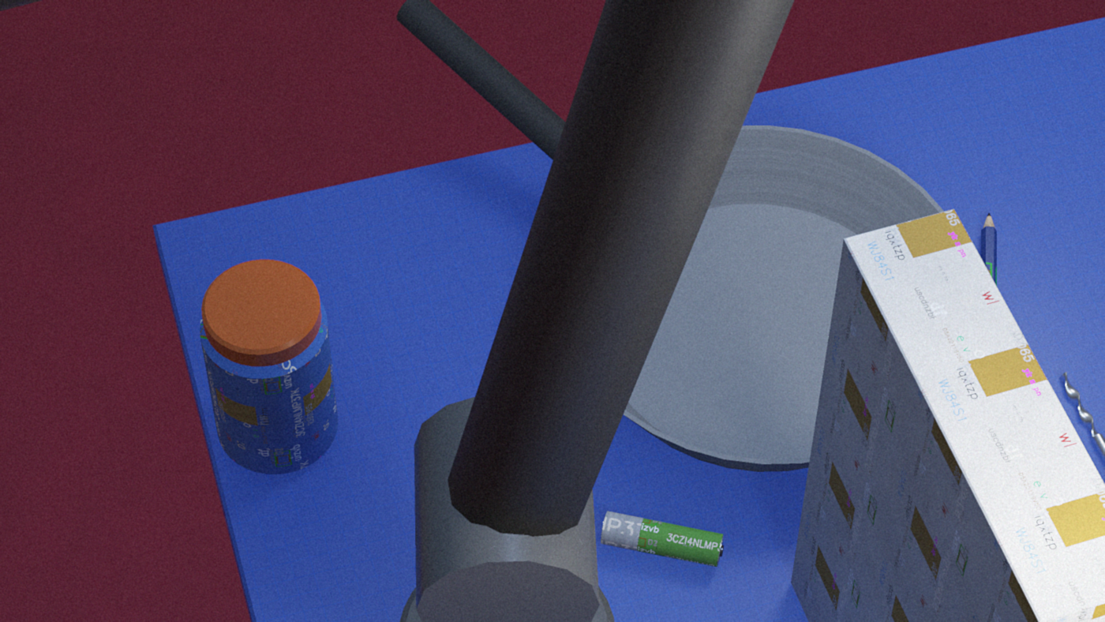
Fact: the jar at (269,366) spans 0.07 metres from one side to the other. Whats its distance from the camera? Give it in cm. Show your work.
Physical span = 7.0 cm (from the question)
Edge pixels: (206, 373), (330, 360)
Span in the image = √((330 − 206)² + (373 − 360)²) = 125 px
Focal length ≈ 2620 px
Distance from the camera = focal length × physical span ÷ span in the image = 2620 × 7.0 ÷ 125 = 146.7 cm
